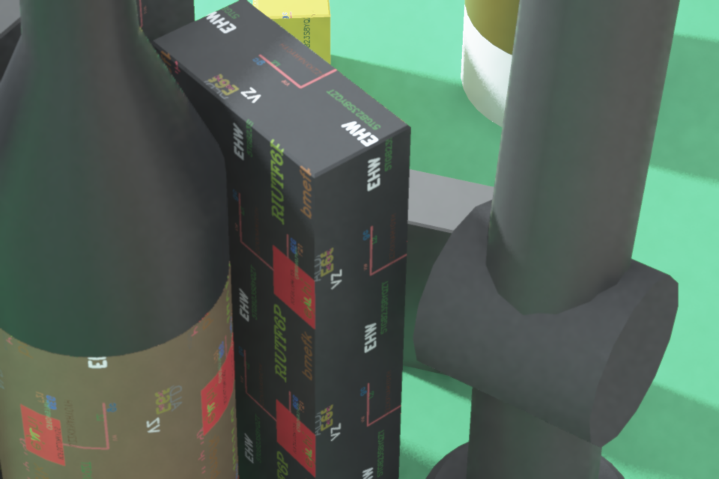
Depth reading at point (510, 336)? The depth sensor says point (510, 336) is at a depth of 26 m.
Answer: 26 m can't be right. It looks like about 26.3 inches.
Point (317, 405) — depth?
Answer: 28.1 inches
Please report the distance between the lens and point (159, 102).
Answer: 24.1 inches
